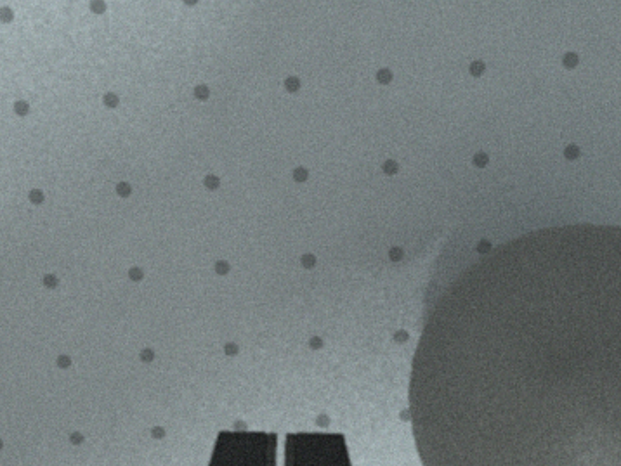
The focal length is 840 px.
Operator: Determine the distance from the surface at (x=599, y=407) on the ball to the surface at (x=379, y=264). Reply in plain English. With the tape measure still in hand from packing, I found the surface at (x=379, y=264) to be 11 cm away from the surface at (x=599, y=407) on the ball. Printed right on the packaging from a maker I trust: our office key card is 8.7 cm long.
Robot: The straight-line distance between the surface at (x=599, y=407) on the ball and the surface at (x=379, y=264) is 11 cm.
